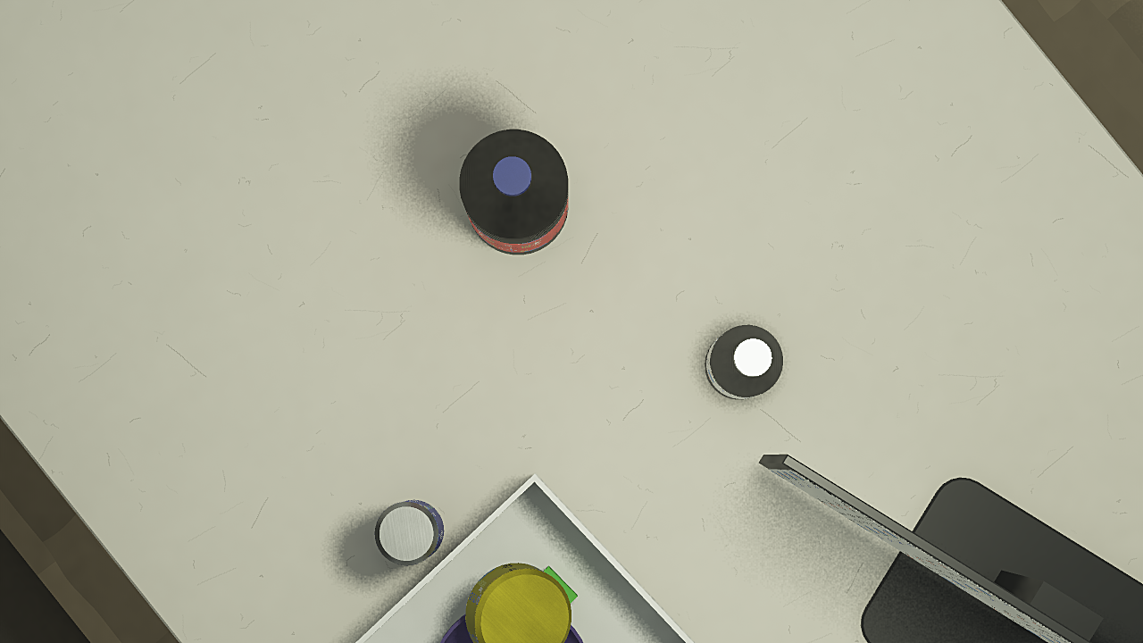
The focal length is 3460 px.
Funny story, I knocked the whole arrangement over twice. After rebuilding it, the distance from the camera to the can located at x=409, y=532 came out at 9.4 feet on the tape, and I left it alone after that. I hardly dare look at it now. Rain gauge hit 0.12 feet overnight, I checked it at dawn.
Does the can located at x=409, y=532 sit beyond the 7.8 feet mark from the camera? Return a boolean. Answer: True
